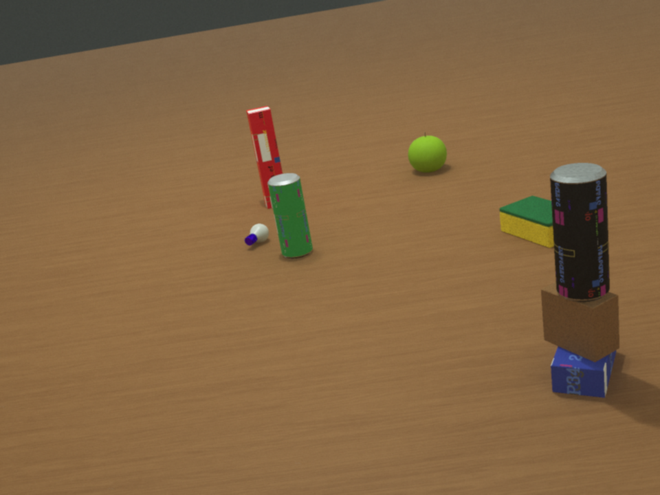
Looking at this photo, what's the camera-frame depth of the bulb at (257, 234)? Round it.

135 cm

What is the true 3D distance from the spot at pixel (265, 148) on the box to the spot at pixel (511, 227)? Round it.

53 cm

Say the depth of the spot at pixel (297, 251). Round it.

127 cm

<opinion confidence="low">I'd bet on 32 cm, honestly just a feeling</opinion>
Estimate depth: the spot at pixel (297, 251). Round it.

127 cm

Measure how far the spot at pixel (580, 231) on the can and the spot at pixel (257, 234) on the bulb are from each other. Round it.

70 cm

